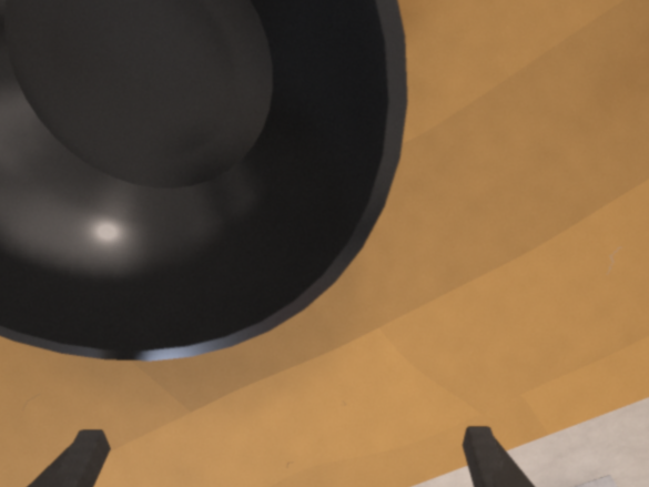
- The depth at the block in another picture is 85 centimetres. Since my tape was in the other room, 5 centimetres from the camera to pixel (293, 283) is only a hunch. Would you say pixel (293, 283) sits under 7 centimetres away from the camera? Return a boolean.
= false
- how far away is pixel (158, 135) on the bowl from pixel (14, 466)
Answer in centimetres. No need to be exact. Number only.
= 16
